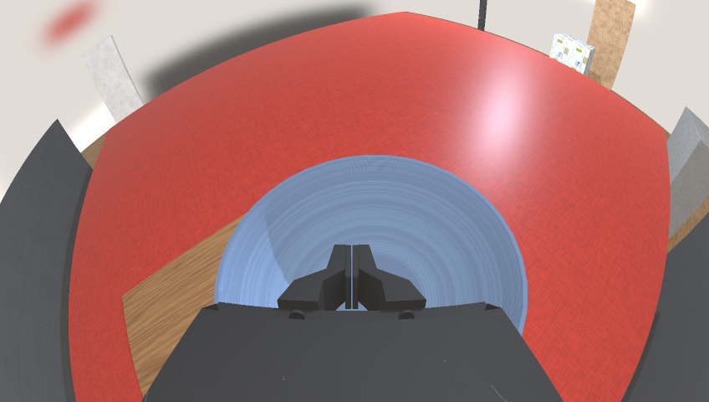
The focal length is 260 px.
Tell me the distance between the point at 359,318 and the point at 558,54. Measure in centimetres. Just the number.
237.9

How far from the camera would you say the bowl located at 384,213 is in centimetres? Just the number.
21.8

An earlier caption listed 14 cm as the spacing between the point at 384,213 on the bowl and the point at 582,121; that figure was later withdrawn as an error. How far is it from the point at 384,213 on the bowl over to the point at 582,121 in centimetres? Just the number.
42

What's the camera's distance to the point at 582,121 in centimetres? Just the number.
32.5

